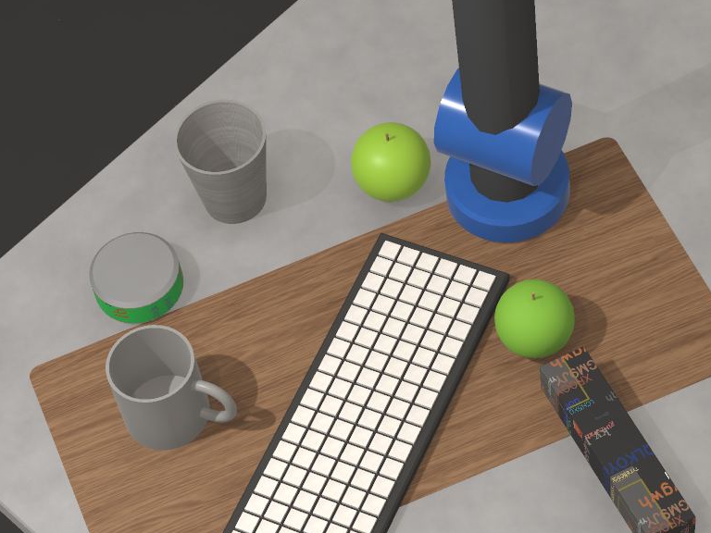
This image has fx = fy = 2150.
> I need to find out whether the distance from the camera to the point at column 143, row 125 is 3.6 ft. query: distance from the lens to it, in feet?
10.2 ft
